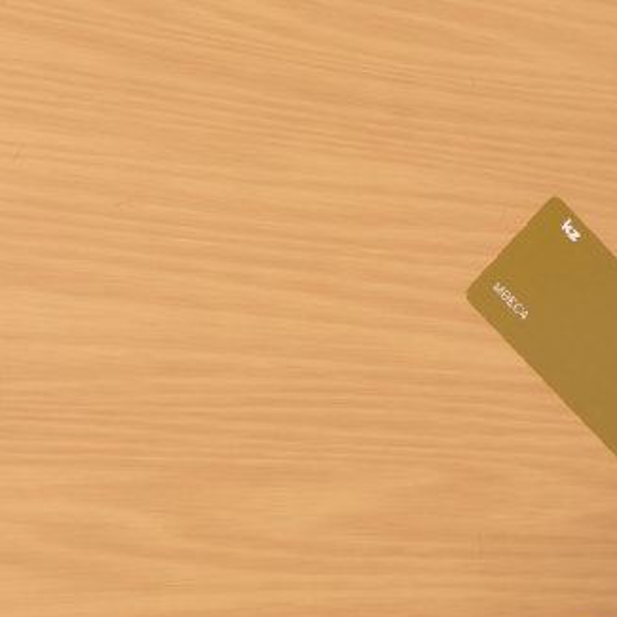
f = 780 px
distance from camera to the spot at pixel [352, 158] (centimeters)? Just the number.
25.5

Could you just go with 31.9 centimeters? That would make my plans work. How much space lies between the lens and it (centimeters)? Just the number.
25.5

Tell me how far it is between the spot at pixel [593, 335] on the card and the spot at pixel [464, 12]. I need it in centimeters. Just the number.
12.6

